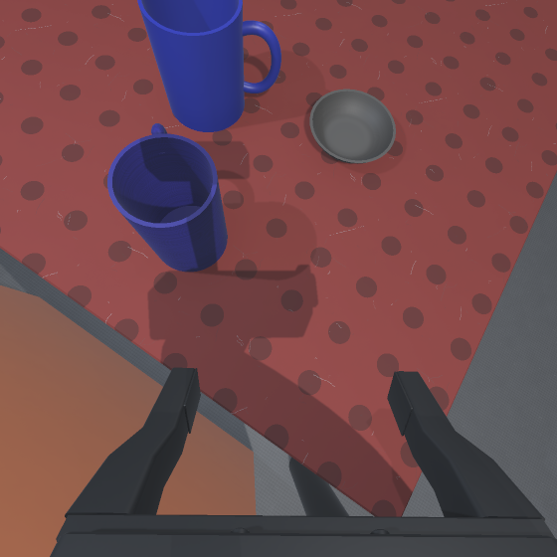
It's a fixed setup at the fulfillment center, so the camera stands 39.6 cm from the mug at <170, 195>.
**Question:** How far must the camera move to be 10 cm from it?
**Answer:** 29.6 cm.

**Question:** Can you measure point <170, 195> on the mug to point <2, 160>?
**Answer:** 25.7 cm.

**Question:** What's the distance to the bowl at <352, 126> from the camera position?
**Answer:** 49.4 cm.

